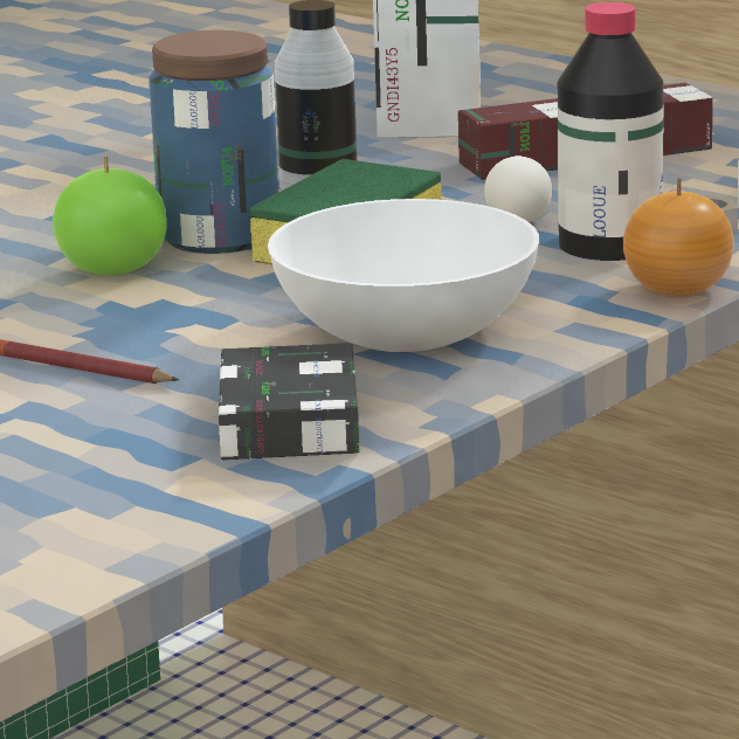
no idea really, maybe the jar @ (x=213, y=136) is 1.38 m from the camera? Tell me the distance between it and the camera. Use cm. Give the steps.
True size ≈ 13.7 cm
Opposite edges: (208, 30), (220, 253)
Size in the image = √((220 − 208)² + (253 − 30)²) = 223 px
Focal length ≈ 2530 px
Depth = focal length × true size ÷ size in the image = 2530 × 13.7 ÷ 223 = 155.4 cm
